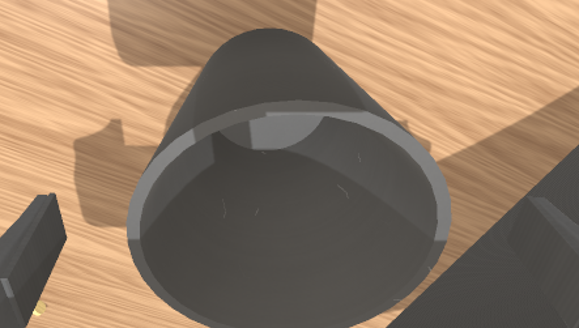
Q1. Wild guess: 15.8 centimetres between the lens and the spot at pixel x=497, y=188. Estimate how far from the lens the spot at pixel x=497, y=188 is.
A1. Approx. 20.7 centimetres.

